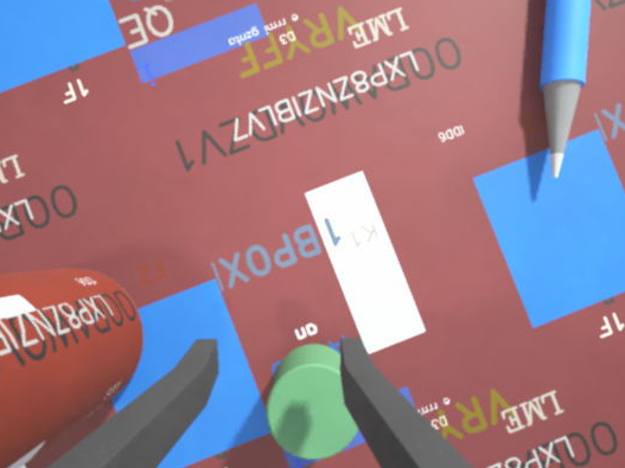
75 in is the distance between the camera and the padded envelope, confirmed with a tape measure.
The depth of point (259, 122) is 8 in.
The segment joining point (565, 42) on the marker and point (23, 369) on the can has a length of 9 in.
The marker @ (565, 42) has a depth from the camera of 7 in.
